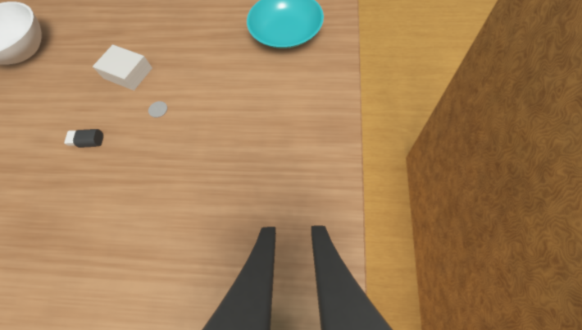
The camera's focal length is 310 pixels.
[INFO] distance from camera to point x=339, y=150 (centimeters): 35.9
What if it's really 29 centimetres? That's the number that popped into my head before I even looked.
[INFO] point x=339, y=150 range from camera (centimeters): 35.9
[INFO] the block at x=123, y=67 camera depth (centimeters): 40.9
